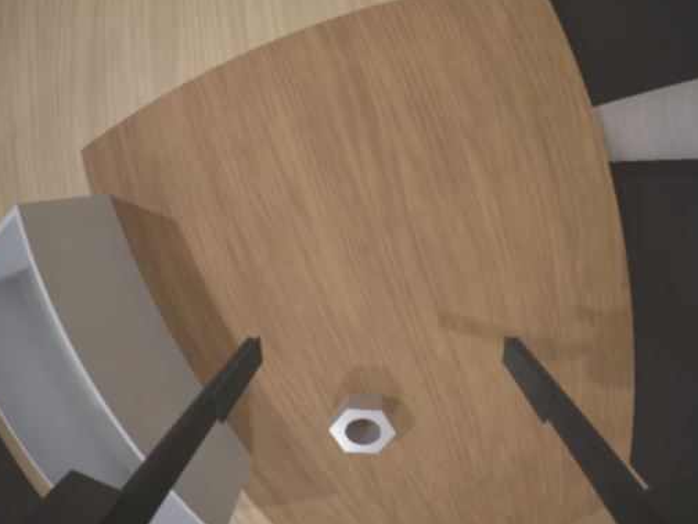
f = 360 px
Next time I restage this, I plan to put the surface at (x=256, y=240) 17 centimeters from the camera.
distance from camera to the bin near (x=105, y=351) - 17.1 centimeters
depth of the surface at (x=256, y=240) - 21.8 centimeters
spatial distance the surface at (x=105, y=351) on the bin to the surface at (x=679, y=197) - 69.1 centimeters
